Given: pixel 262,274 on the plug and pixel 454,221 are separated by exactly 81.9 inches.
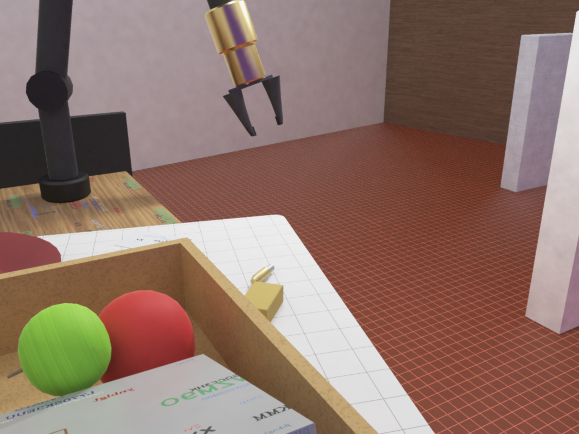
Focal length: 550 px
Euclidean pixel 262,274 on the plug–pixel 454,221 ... 81.9 inches.
